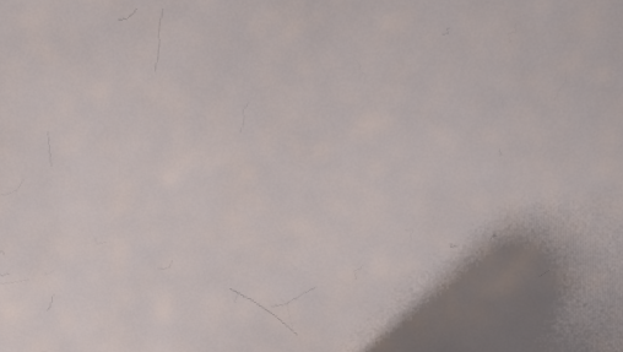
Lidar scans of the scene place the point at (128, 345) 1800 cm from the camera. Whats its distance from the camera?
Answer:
1800 cm can't be right. It looks like about 19.5 cm.
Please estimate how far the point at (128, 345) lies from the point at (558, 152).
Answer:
around 13.6 cm
